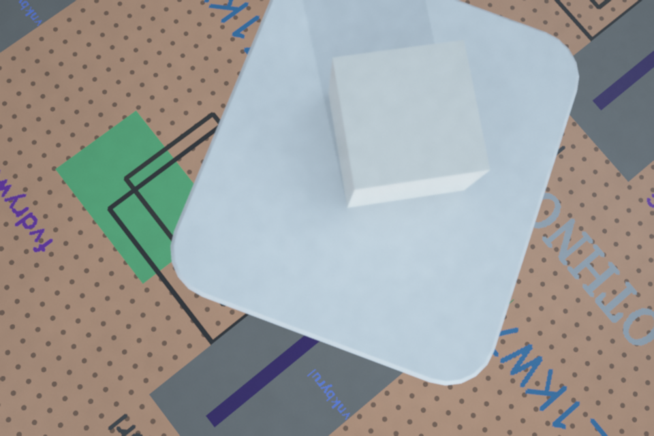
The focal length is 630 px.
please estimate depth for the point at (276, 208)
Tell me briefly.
About 0.15 m.
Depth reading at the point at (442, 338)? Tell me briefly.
About 0.147 m.
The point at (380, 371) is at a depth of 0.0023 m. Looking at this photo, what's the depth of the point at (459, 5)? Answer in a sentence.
The point at (459, 5) sits about 0.16 m away.
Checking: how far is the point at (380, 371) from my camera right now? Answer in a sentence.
About 0.335 m, going by the photo. Is 0.0023 m a typo?
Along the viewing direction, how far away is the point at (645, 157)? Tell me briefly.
About 0.359 m.
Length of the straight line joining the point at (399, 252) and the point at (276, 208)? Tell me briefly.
approx 0.031 m
